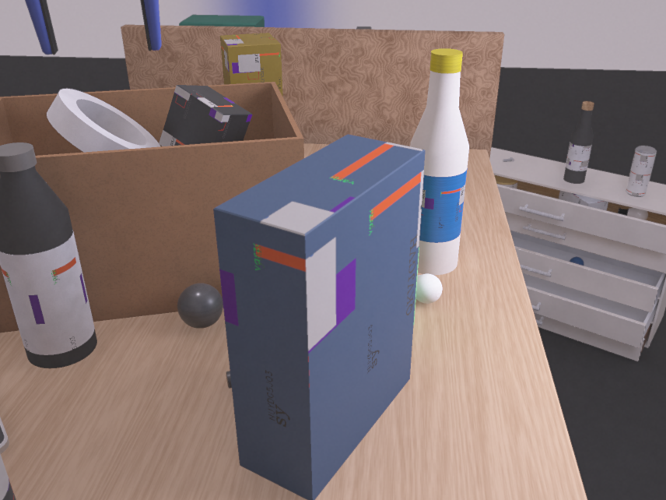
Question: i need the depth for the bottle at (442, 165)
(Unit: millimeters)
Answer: 652

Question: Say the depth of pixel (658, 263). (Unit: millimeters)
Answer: 1790

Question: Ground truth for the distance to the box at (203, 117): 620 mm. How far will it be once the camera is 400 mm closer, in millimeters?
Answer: 220

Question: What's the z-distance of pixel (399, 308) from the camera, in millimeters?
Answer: 492

